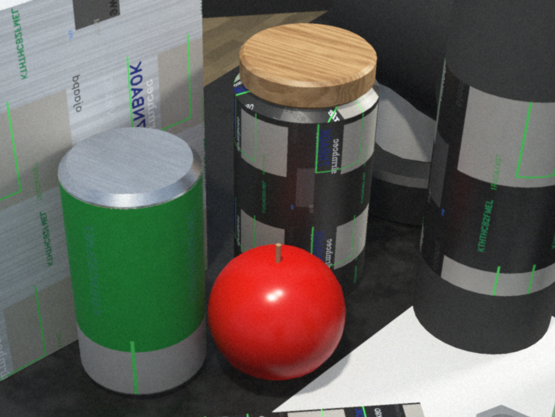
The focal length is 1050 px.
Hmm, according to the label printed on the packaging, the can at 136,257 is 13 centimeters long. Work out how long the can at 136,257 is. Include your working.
True size = 13.0 cm, as given
No estimate is needed, so the answer is 13.0 cm.
